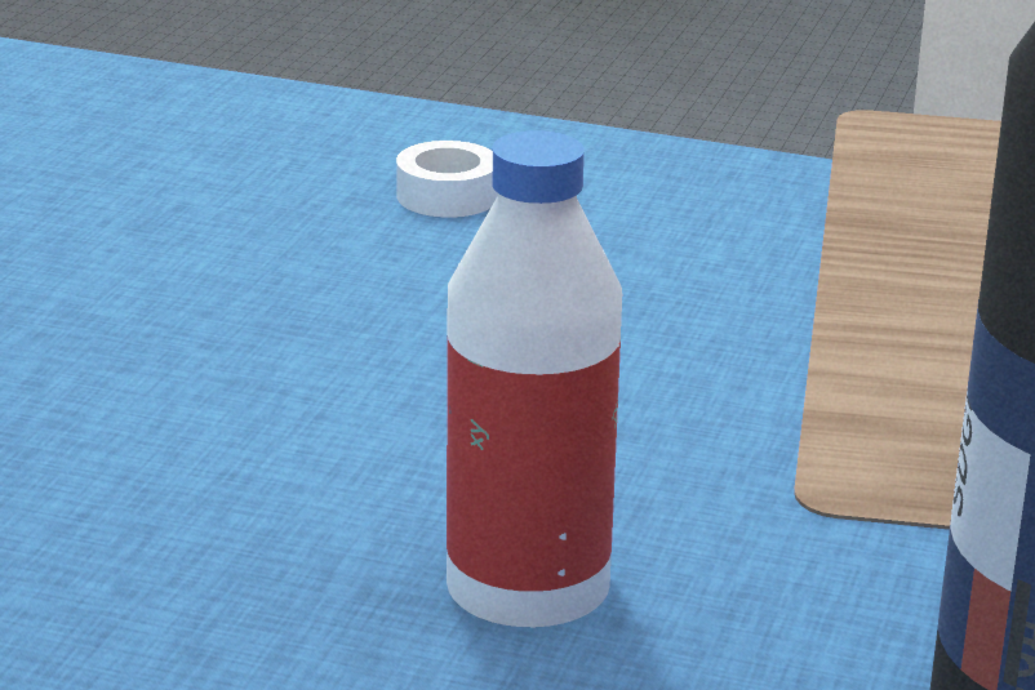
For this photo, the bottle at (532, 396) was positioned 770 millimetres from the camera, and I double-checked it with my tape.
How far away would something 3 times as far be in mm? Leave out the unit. 2310
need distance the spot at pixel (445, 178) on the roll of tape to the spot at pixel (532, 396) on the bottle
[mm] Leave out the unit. 358
